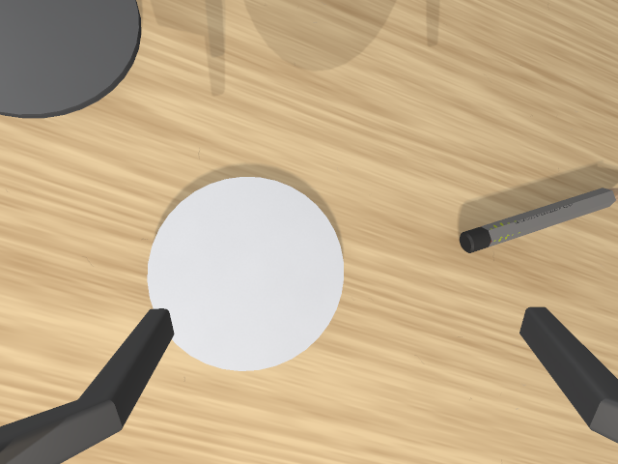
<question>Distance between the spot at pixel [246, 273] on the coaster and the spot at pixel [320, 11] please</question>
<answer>14 cm</answer>
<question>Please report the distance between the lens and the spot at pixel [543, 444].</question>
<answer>18 cm</answer>
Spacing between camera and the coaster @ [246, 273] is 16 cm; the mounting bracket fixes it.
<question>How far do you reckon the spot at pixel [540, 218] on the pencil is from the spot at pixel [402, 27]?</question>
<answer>12 cm</answer>
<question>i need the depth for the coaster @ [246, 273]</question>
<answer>16 cm</answer>
